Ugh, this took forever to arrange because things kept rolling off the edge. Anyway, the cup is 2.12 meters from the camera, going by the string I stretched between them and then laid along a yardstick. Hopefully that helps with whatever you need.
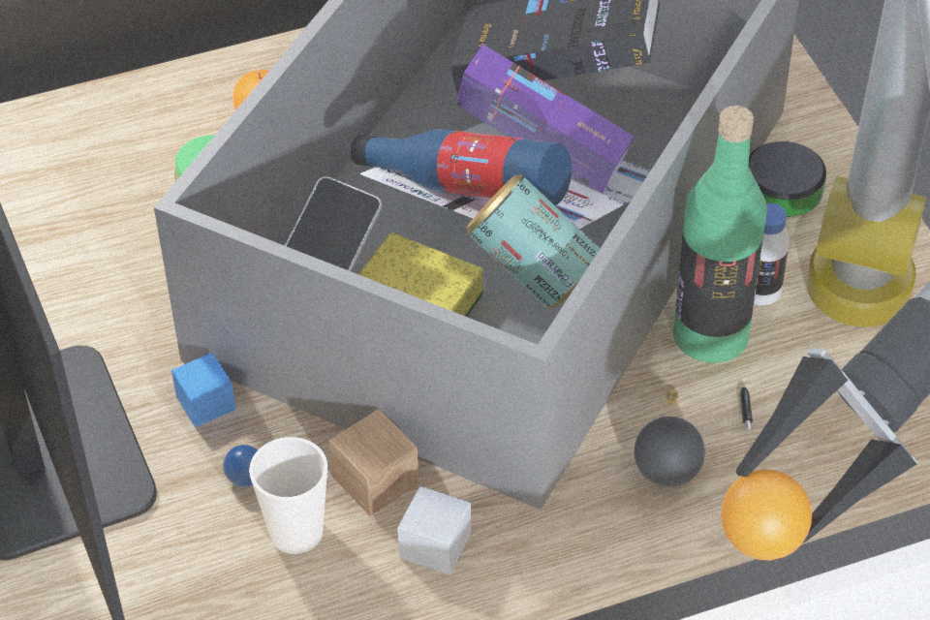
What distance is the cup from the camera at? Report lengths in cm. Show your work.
Distance = 212.0 cm, as given
Answer: 212.0 cm
